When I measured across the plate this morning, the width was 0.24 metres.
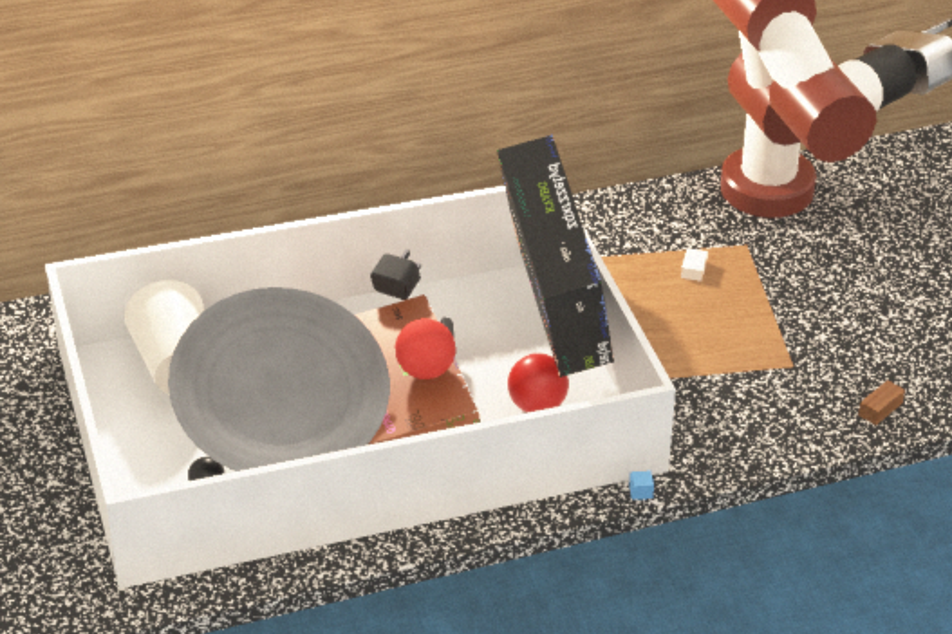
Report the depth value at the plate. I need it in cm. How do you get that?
True size ≈ 24.0 cm (your figure)
Opposite edges: (171, 395), (382, 353)
Apparent size = √((382 - 171)² + (395 - 353)²) = 215 px
Focal length ≈ 2160 px
Distance from the camera = focal length × true size / apparent size = 2160 × 24.0 / 215 = 241.1 cm
